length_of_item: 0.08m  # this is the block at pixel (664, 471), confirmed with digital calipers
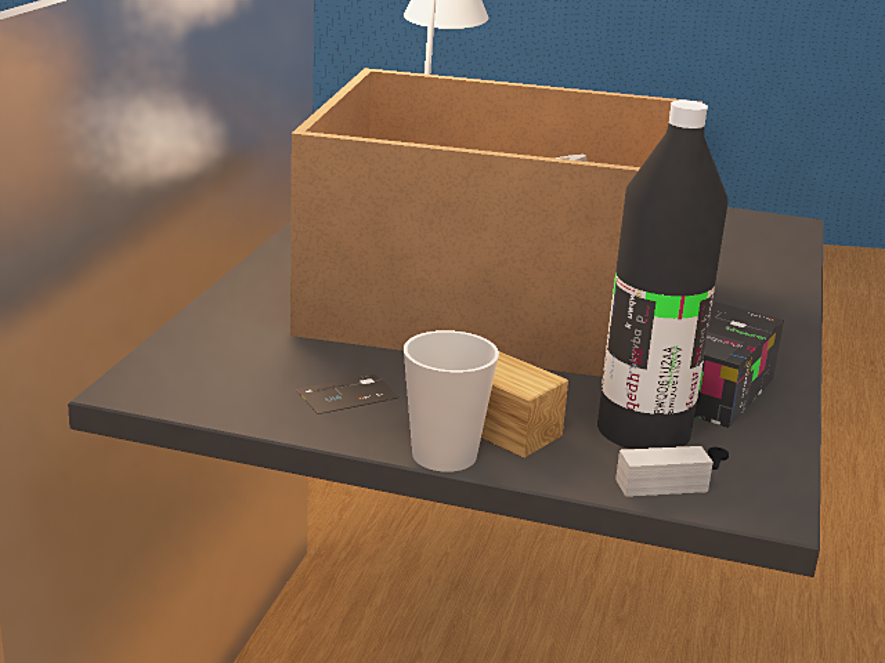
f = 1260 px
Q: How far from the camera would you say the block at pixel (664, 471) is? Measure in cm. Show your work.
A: Physical size = 8.0 cm (as stated)
Endpoints: (617, 473), (711, 468)
Apparent size = sqrt((711 - 617)^2 + (473 - 468)^2) = 94 px
Depth = focal length * physical size / apparent size = 1260 * 8.0 / 94 = 107.2 cm
